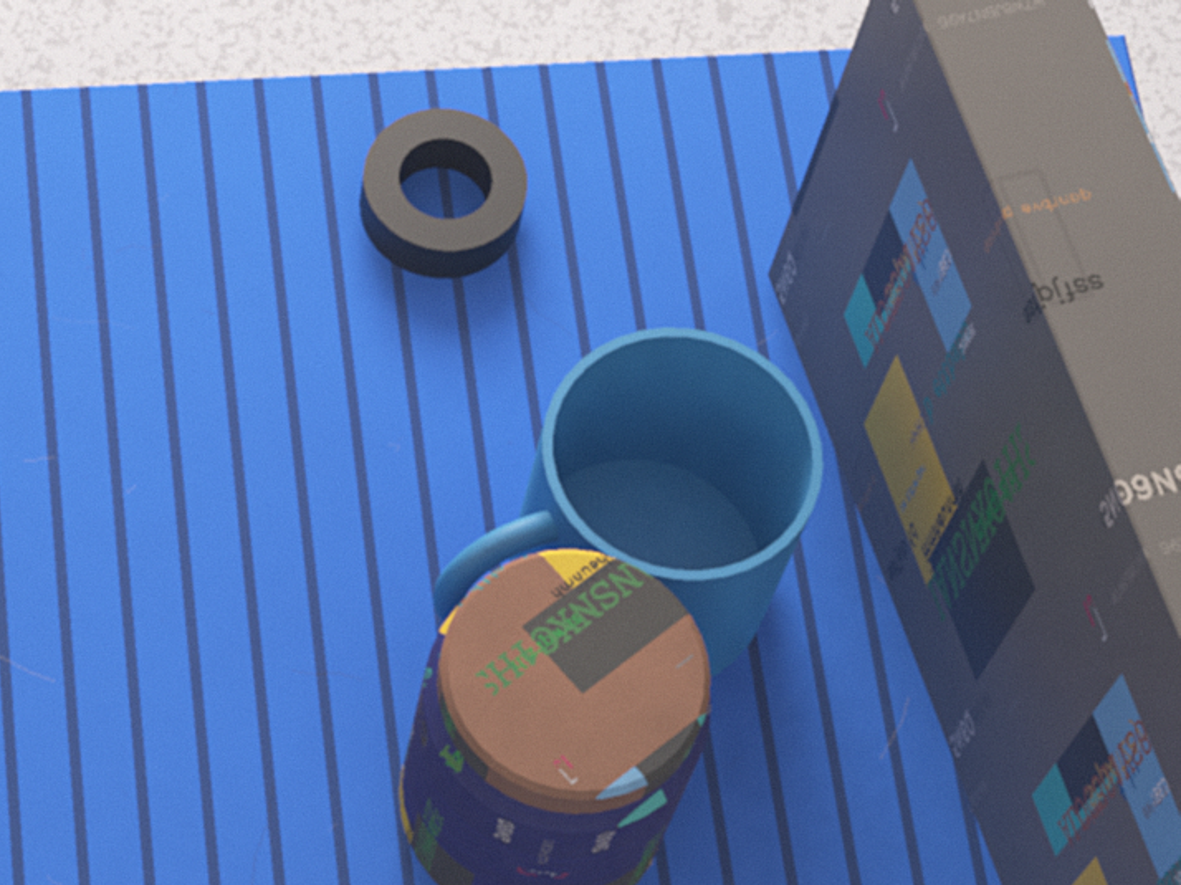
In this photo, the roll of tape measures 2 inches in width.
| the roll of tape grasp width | 2 inches. |
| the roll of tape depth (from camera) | 40 inches. |
